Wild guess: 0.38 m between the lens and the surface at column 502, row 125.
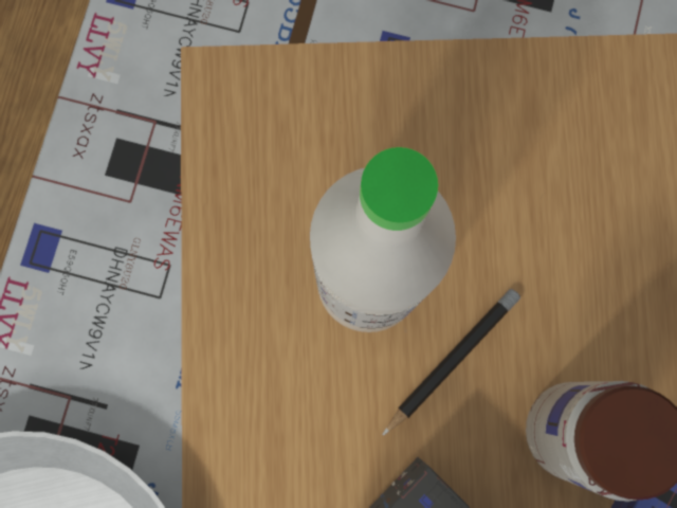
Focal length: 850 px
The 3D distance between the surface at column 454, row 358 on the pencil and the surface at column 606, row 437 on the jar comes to 0.148 m.
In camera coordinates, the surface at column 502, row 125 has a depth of 0.644 m.
